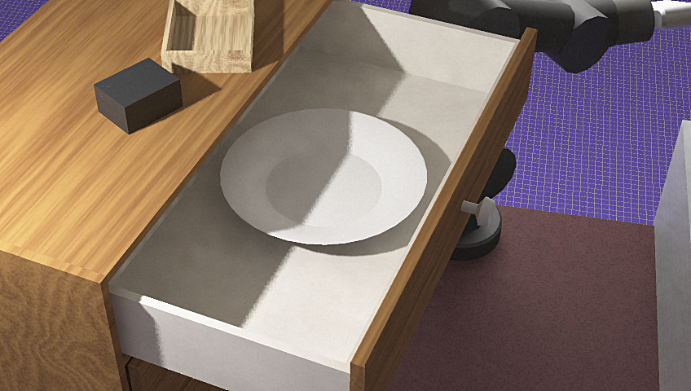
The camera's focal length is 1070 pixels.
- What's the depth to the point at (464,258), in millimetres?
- Roughly 1586 millimetres.
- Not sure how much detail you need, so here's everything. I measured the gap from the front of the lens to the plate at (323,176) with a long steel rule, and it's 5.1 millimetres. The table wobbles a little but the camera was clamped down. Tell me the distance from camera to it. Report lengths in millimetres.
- About 1079 millimetres, going by the photo. Is 5.1 millimetres a typo?
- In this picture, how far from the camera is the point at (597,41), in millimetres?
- 1612 millimetres, roughly.
